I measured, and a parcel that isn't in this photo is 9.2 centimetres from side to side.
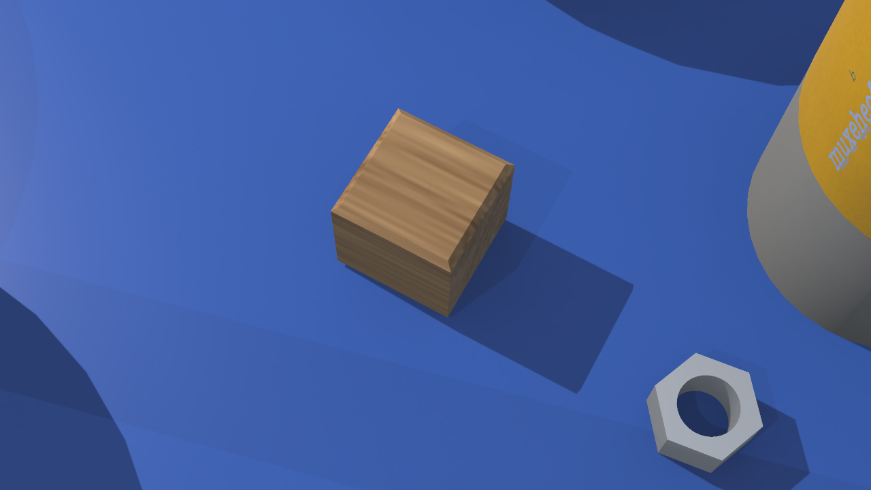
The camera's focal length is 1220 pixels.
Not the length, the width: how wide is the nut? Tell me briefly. Approximately 2.4 centimetres.
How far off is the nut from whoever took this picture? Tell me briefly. Close to 24.7 centimetres.
